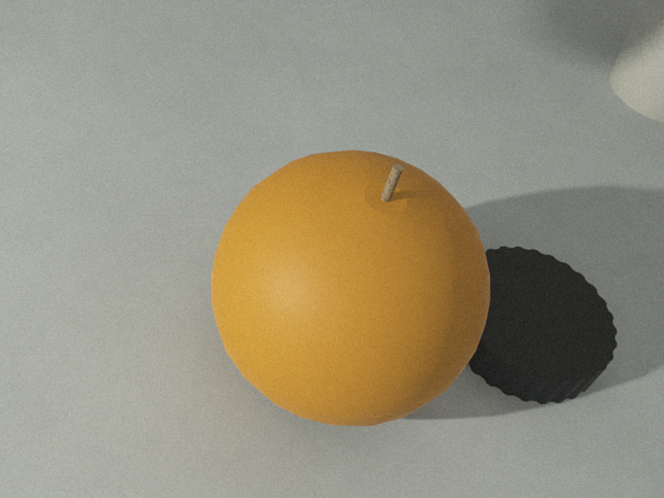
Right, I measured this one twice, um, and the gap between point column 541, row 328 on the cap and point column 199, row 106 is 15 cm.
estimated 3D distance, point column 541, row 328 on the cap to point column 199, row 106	15 cm
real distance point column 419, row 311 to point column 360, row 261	1.8 cm
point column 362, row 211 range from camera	18 cm
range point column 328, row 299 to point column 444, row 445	7.5 cm
